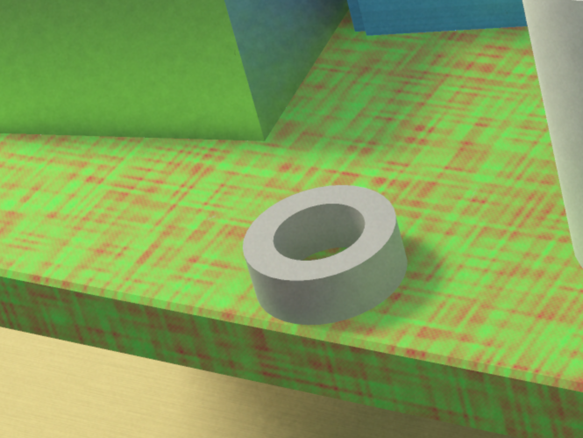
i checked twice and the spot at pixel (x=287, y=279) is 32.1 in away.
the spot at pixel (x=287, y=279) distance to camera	32.1 in
